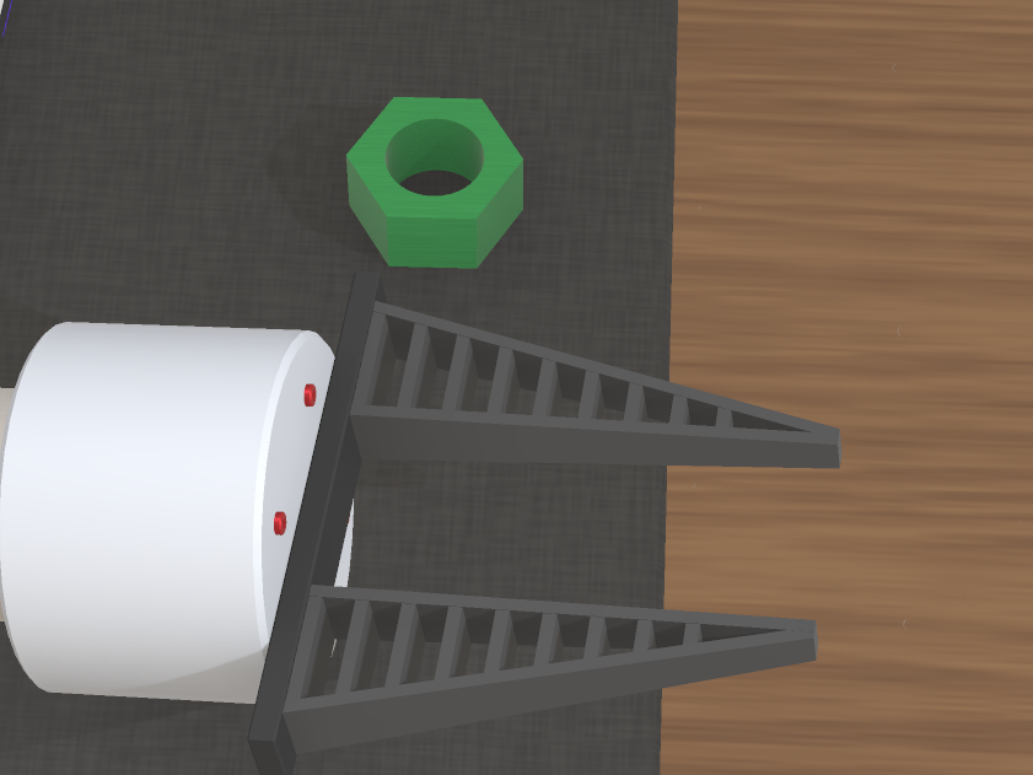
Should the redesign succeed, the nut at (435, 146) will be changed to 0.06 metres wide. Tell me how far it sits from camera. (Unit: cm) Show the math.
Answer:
Real size ≈ 4.4 cm
Endpoints: (348, 183), (522, 183)
Size in the image = 522 − 348 = 174 px
Focal length ≈ 3450 px
Depth = focal length × real size ÷ size in the image = 3450 × 4.4 ÷ 174 = 87.2 cm
